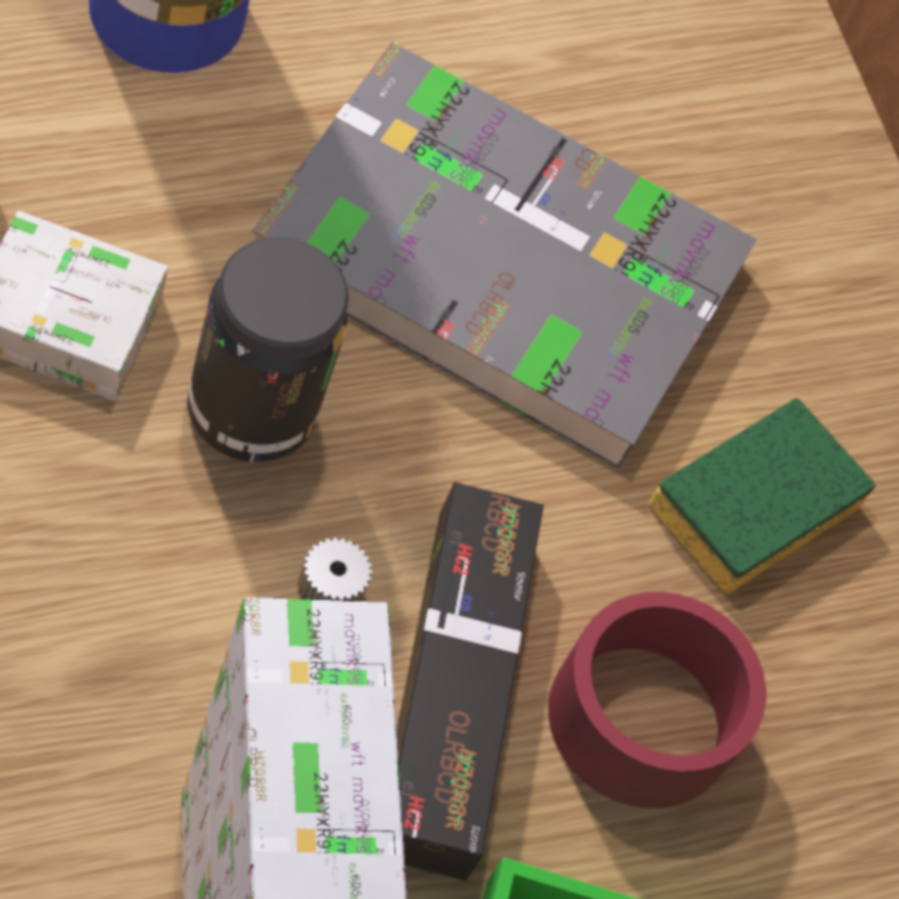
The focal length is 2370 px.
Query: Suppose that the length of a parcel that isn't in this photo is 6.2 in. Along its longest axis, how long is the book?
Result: around 8.8 in
